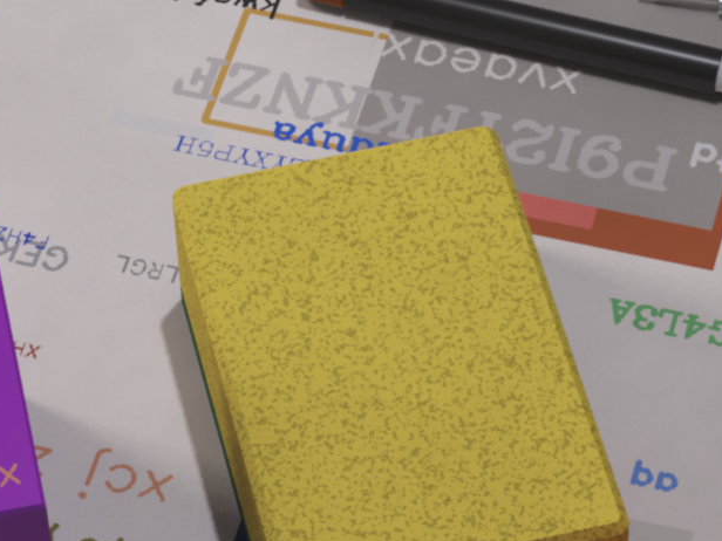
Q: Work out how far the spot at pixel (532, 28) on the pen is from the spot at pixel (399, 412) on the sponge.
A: 14 centimetres.
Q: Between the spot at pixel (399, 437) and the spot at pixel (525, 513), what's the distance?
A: 3.3 centimetres.
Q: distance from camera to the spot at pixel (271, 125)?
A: 99.9 centimetres.
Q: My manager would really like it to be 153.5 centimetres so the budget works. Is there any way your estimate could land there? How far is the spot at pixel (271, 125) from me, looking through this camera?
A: 99.9 centimetres.
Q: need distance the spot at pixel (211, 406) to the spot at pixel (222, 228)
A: 4.3 centimetres.
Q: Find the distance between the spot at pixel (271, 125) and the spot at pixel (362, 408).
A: 12 centimetres.
